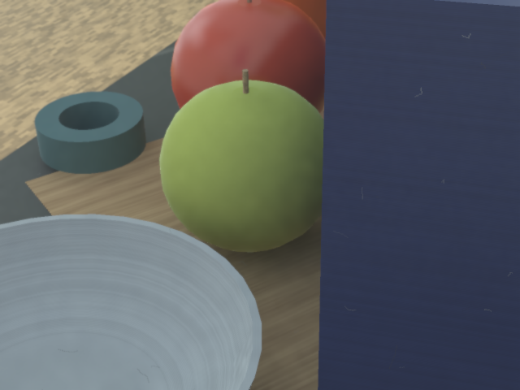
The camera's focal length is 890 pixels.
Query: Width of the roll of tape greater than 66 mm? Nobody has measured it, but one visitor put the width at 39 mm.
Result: No.
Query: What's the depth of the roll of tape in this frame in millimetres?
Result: 450 mm.
